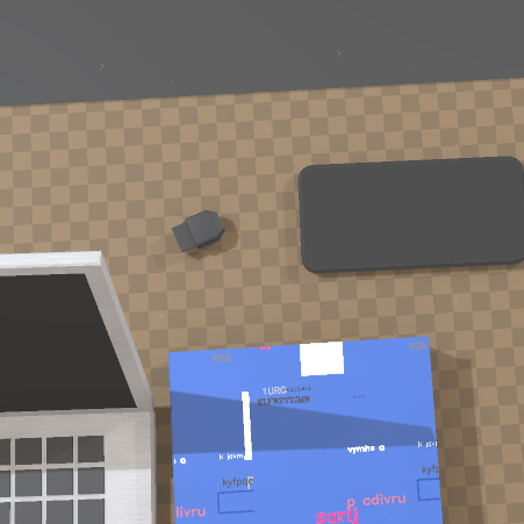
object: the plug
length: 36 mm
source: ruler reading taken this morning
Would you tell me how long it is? 36 mm.
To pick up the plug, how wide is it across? 24 mm.
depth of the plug 1014 mm.
